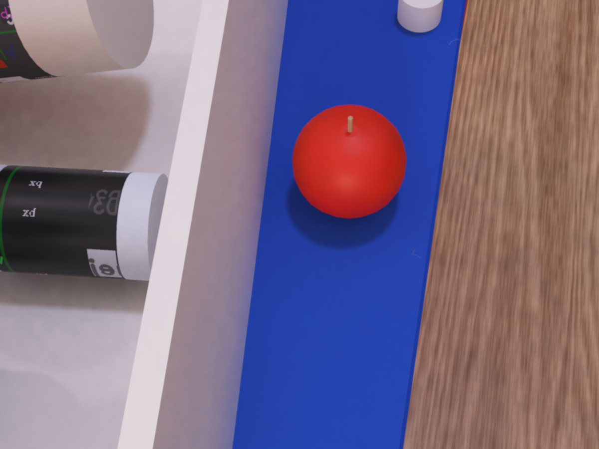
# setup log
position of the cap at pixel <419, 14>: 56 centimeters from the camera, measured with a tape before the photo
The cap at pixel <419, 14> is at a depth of 56 centimeters.
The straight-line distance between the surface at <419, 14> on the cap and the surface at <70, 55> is 22 centimeters.
